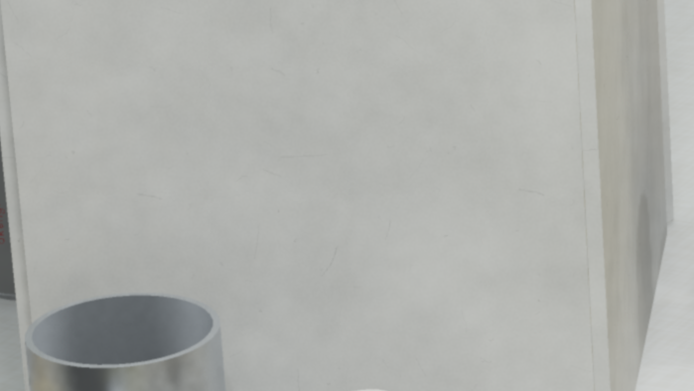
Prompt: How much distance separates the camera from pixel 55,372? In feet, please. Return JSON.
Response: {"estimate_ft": 6}

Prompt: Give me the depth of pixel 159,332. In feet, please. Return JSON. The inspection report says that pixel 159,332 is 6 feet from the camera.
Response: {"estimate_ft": 6}

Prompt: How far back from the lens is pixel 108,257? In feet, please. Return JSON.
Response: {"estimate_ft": 6}

